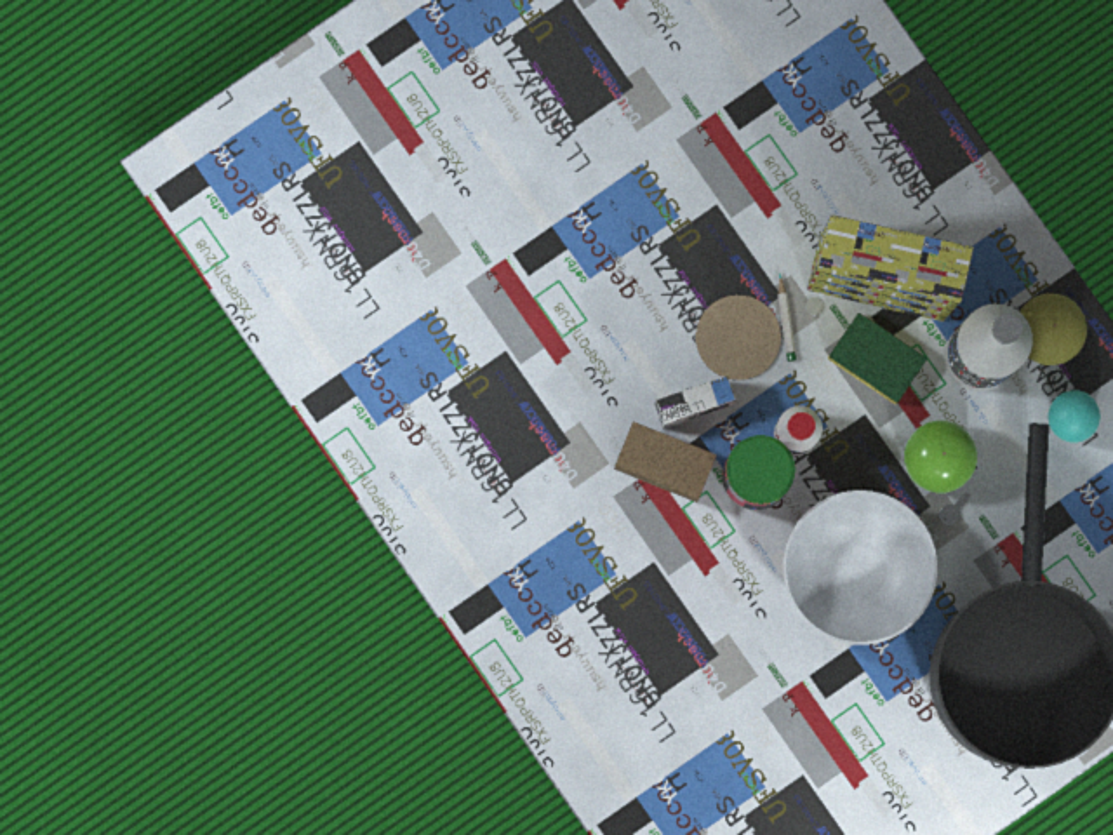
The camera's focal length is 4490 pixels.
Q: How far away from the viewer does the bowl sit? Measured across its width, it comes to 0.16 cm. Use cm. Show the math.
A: 0.16 cm can't be right, so I'll go by the picture.
Actual size ≈ 16.5 cm
Endpoints: (806, 514), (914, 622)
Size in pixels = √((914 − 806)² + (622 − 514)²) = 153 px
Depth = focal length × actual size / size in pixels = 4490 × 16.5 / 153 = 484.2 cm
